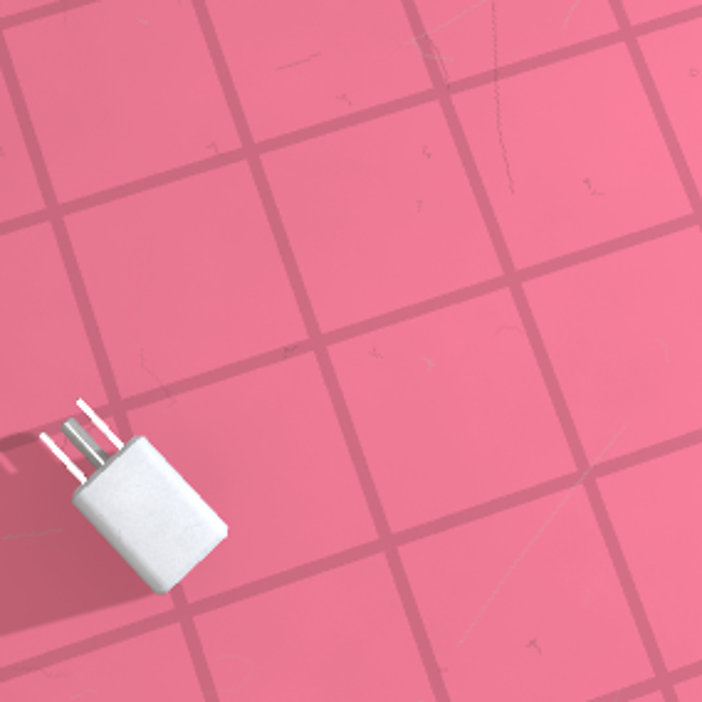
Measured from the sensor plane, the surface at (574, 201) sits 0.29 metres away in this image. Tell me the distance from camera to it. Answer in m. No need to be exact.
0.29 metres
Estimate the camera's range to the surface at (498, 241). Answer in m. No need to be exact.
0.29 metres
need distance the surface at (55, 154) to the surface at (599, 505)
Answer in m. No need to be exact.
0.16 metres
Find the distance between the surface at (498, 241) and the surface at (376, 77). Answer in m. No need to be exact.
0.05 metres
